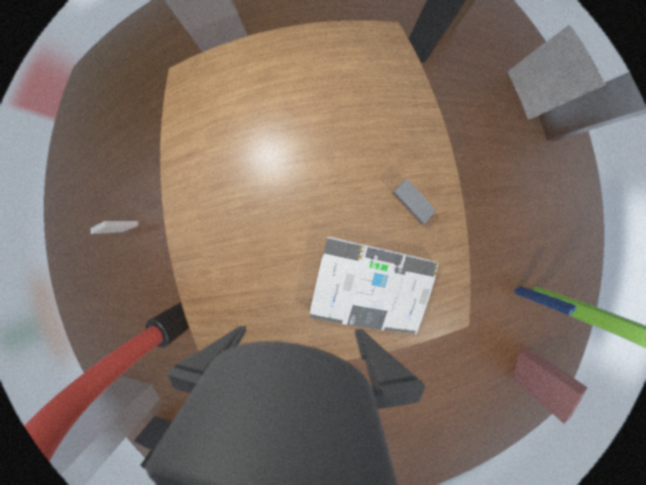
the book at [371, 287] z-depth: 42 cm.
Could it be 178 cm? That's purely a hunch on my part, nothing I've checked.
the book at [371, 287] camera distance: 42 cm.
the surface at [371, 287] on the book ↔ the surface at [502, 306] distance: 182 cm.
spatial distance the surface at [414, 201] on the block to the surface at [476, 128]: 160 cm.
